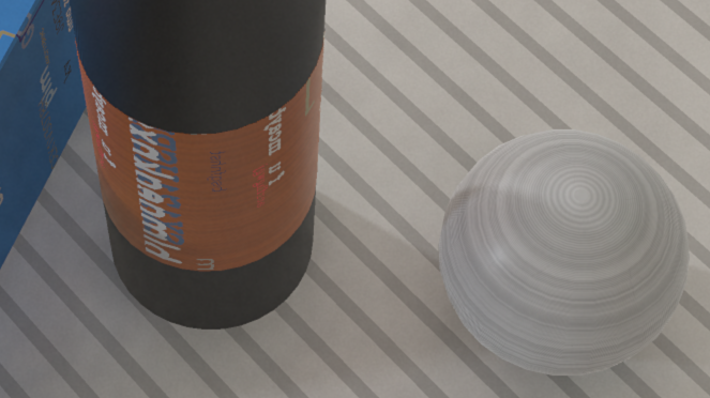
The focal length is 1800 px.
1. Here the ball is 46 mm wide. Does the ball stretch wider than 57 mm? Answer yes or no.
no
